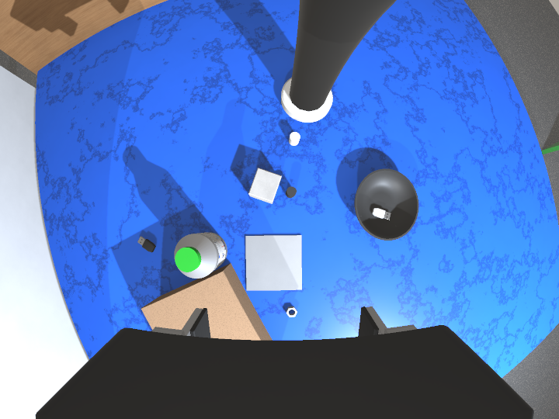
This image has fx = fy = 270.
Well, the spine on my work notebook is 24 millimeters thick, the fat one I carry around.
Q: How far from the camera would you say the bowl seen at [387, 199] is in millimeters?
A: 445 millimeters
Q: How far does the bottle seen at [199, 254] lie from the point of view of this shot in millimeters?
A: 317 millimeters
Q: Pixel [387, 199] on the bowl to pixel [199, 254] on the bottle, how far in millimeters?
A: 320 millimeters
